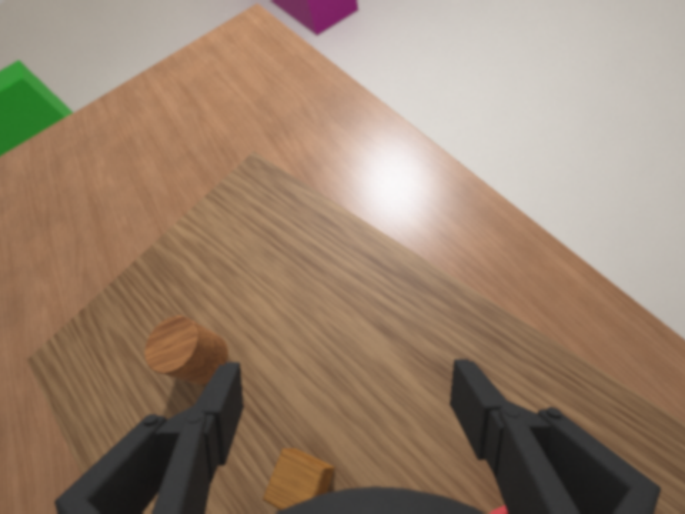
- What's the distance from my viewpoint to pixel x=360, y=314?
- 328mm
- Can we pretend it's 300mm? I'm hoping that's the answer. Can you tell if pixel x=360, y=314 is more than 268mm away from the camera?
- Yes
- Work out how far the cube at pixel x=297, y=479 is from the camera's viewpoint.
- 246mm
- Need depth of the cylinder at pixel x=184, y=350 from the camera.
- 287mm
